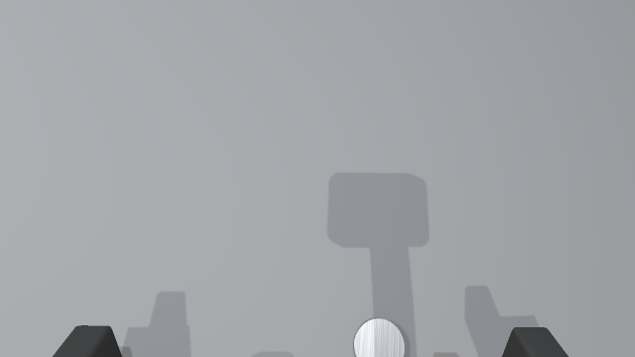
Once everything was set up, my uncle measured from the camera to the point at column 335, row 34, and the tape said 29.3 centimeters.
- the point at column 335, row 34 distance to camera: 29.3 centimeters
